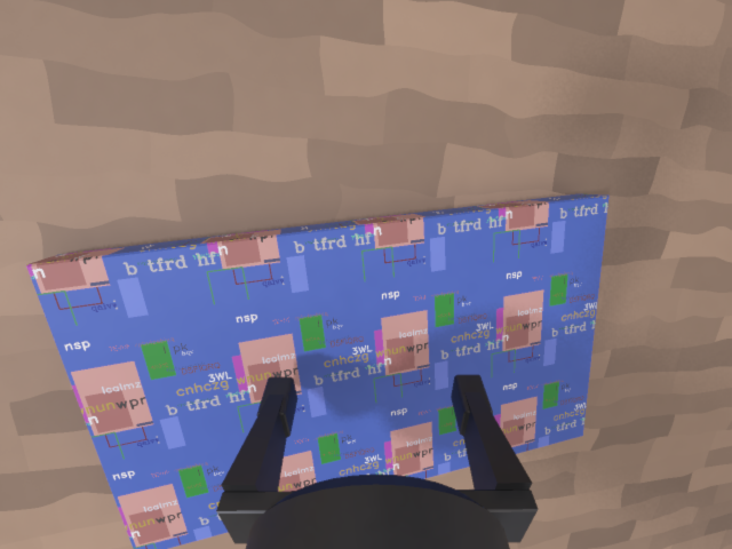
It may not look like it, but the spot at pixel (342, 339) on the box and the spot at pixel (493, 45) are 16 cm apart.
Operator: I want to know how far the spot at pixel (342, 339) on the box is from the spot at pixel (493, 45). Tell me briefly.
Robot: According to the information above, 16 cm.
